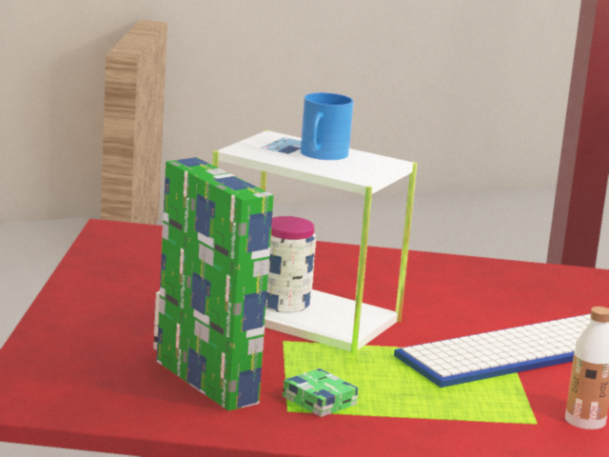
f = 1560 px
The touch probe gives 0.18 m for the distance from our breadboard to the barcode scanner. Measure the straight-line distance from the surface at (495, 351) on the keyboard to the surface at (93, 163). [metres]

2.68 m

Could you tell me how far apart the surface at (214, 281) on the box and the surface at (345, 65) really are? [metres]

3.04 m

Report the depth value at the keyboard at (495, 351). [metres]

2.52 m

